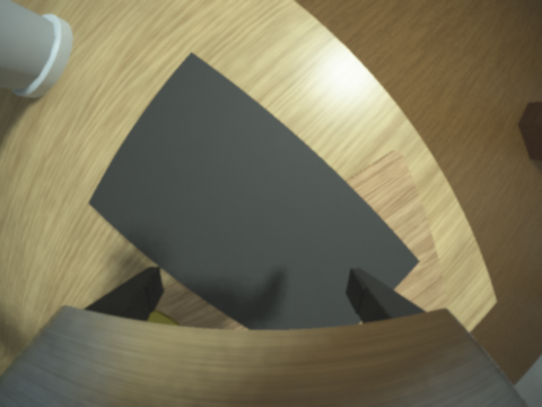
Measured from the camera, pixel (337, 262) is 18 centimeters away.
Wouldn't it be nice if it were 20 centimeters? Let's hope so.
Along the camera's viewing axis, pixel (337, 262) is 18 centimeters out.
